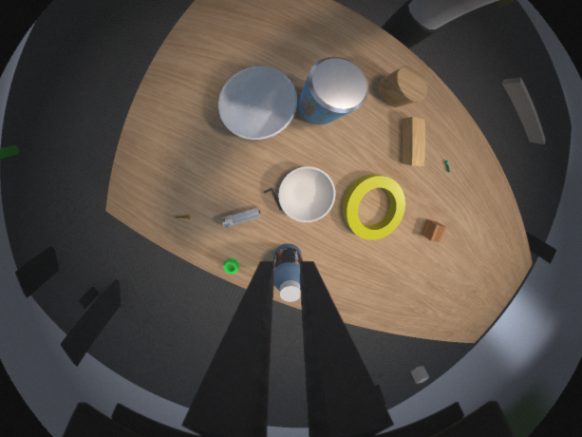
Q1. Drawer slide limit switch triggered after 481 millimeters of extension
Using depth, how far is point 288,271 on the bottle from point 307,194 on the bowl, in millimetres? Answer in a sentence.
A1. A straight line from point 288,271 on the bottle to point 307,194 on the bowl would be 127 millimeters long.

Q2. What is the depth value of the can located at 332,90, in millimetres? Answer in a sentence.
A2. Measured from the camera, the can located at 332,90 is 170 millimeters away.

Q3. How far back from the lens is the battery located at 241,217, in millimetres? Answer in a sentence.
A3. Measured from the camera, the battery located at 241,217 is 319 millimeters away.

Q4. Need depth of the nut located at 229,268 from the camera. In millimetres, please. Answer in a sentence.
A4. The distance between the lens and the nut located at 229,268 is 365 millimeters.

